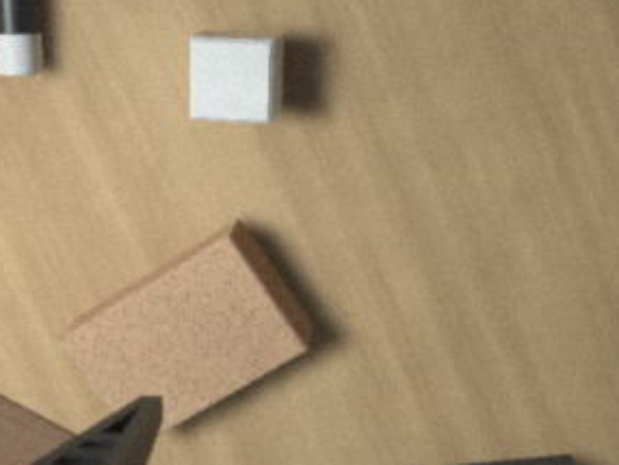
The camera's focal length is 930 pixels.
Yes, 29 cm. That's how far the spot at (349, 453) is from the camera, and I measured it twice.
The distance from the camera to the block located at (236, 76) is 23.6 cm.
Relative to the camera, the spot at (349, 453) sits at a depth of 29 cm.
